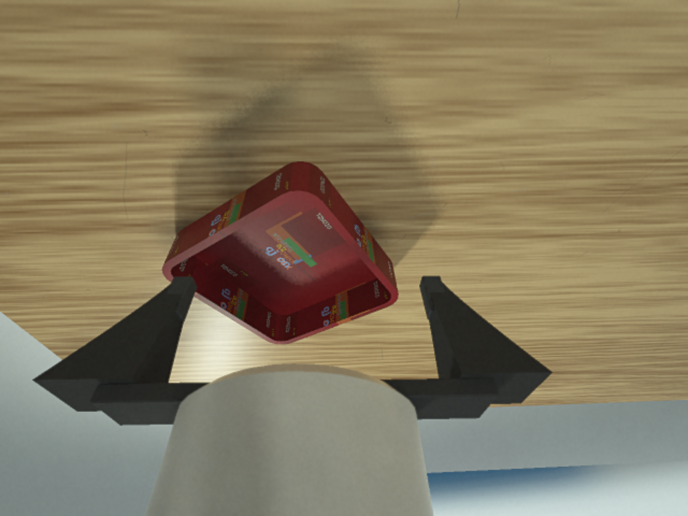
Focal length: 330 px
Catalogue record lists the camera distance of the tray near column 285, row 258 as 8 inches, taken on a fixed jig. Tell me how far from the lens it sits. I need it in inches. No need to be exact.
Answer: Based on your figure, 8 inches.
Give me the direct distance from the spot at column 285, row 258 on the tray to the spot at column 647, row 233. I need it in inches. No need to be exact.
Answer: Straight line: 9 inches.
